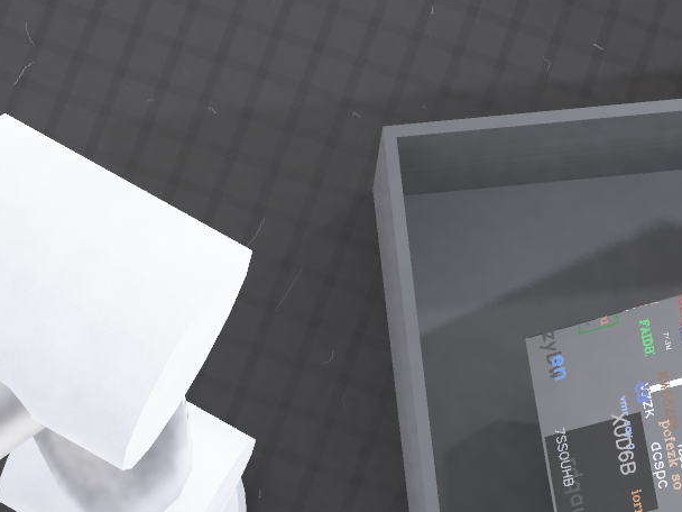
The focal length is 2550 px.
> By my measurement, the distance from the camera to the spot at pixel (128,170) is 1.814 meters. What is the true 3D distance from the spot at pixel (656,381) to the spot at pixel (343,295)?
0.252 meters
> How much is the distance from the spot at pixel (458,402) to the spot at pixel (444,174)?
0.159 meters
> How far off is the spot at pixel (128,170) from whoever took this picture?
1.814 meters
